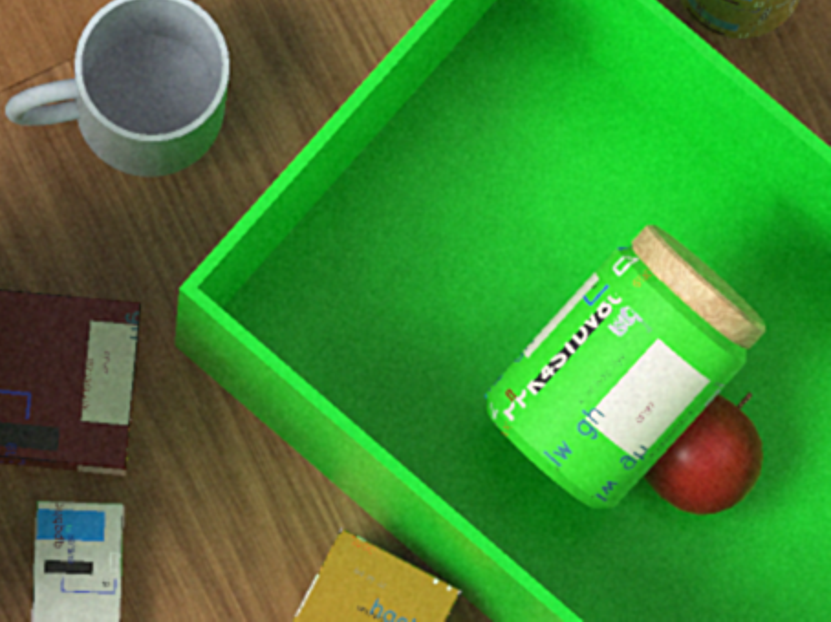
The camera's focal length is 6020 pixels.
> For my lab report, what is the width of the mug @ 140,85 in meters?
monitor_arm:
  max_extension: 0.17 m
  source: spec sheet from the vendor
0.09 m
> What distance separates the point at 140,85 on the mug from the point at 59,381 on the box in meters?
0.16 m
